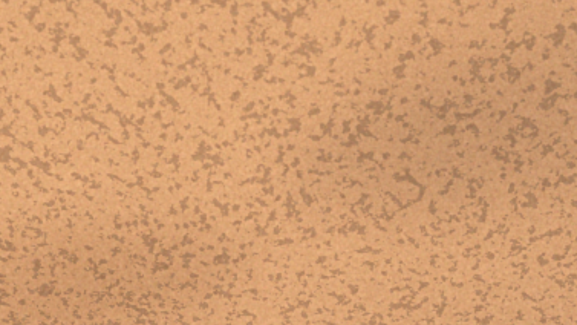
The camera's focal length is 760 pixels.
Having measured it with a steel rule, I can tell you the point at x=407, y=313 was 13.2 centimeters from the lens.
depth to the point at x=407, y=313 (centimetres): 13.2
